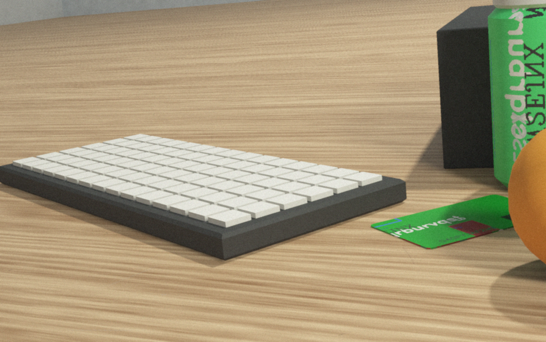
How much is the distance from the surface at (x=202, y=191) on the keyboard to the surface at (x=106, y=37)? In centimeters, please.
206.1cm
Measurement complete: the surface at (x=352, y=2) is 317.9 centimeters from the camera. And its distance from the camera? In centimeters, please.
317.9cm
